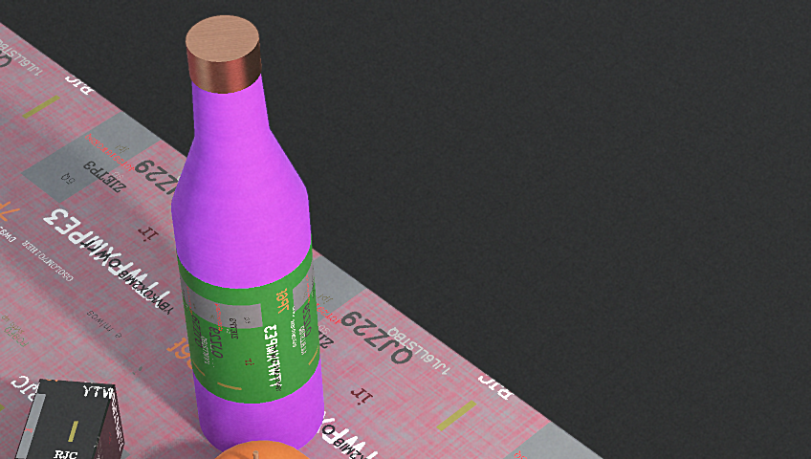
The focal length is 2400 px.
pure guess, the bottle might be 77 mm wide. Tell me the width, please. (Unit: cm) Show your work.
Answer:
Distance from the camera ≈ 104.5 cm
Opposite edges: (175, 239), (310, 228)
Apparent size = sqrt((310 - 175)^2 + (239 - 228)^2) = 135 px
True size = distance from the camera * apparent size / focal length = 104.5 * 135 / 2400 = 5.9 cm
